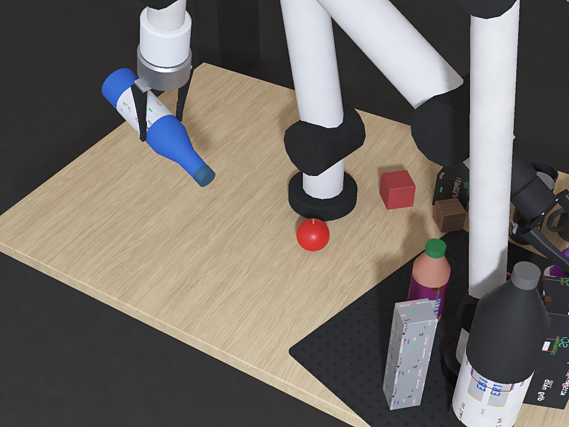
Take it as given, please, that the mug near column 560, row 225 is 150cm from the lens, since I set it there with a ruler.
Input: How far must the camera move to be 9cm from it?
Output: That comes to 141cm.
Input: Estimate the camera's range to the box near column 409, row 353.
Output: The depth is 110cm.
